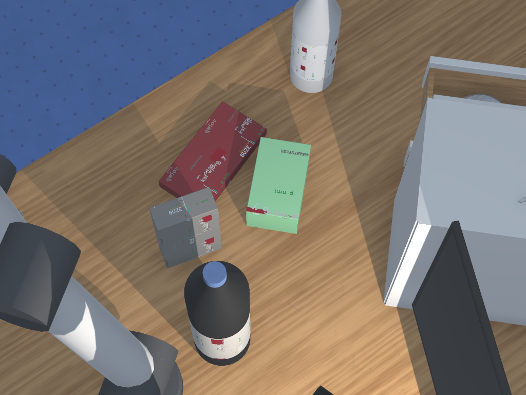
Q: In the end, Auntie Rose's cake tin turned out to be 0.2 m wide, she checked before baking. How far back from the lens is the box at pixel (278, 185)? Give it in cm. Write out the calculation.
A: True size ≈ 14.6 cm
Endpoints: (270, 229), (285, 141)
Size in the image = √((285 - 270)² + (229 - 141)²) = 89 px
Focal length ≈ 980 px
Depth = focal length × true size / size in the image = 980 × 14.6 / 89 = 160.8 cm
